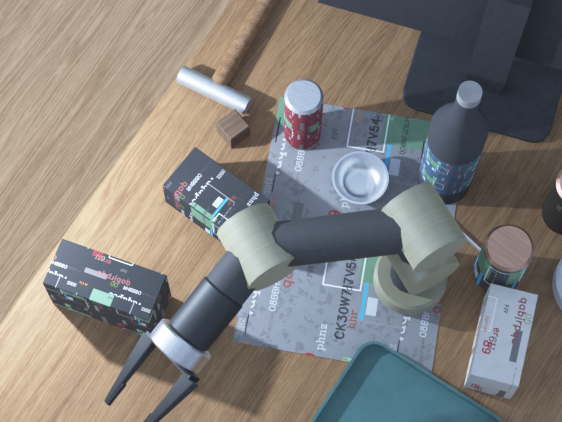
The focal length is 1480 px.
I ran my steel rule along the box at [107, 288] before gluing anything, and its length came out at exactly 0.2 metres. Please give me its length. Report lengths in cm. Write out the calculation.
Real span ≈ 20.0 cm (as stated)
So the length is 20.0 cm.
